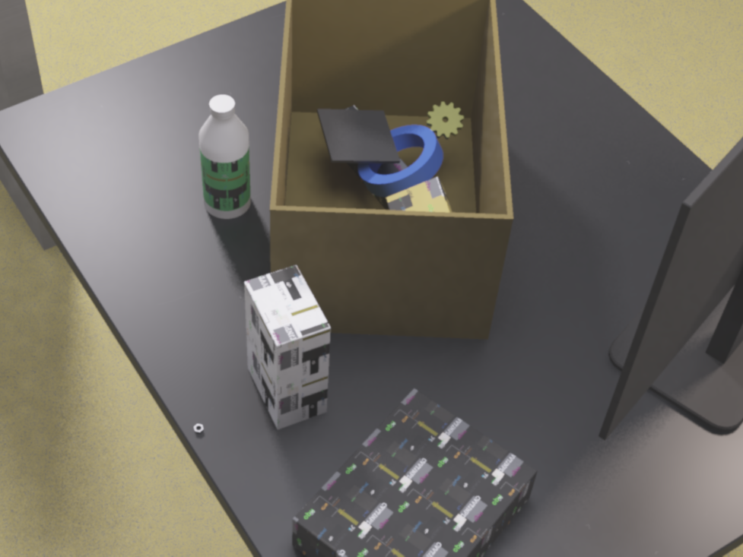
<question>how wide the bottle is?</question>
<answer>0.06 m</answer>
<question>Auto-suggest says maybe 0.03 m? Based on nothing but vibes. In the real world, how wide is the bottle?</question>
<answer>0.06 m</answer>
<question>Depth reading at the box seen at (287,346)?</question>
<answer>1.33 m</answer>
